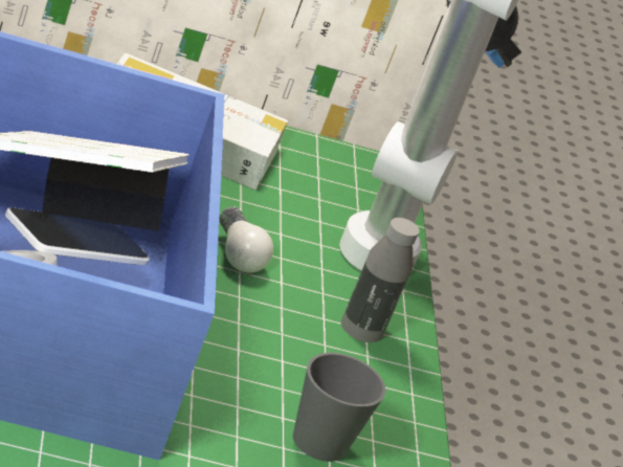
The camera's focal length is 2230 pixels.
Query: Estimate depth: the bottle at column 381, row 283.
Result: 7.3 feet.
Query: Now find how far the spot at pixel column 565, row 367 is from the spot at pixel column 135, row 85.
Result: 5.9 feet.
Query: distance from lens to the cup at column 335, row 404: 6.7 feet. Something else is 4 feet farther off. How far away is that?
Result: 10.7 feet.
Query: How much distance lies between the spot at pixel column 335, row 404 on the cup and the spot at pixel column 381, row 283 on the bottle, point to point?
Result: 0.7 feet.
